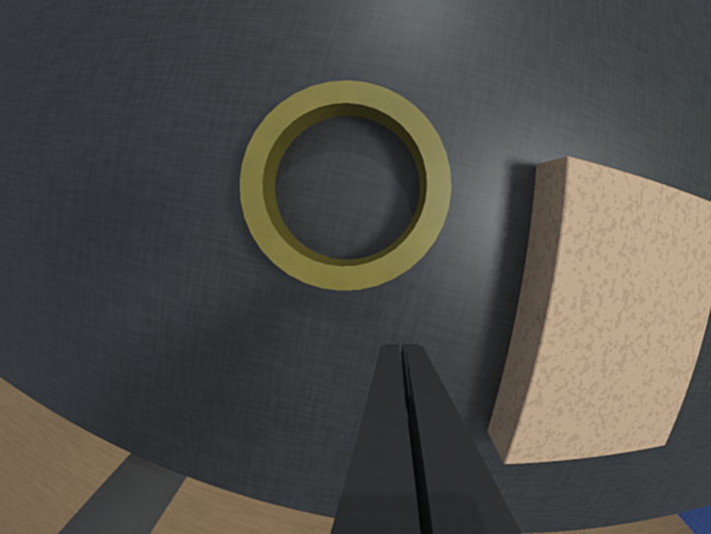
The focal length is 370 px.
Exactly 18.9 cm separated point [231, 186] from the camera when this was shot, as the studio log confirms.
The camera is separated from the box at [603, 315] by 15.6 cm.
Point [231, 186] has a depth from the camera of 18.9 cm.
